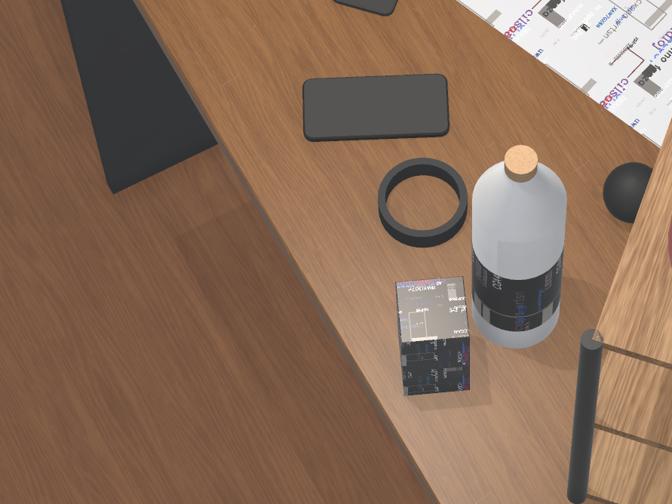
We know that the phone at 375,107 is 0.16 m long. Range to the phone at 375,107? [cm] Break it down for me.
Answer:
Physical size: about 16.0 cm (given)
Edges: (303, 110), (448, 104)
Size in pixels = sqrt((448 - 303)^2 + (110 - 104)^2) = 145 px
Focal length: about 2670 px
Depth = focal length * physical size / size in pixels = 2670 * 16.0 / 145 = 294.6 cm
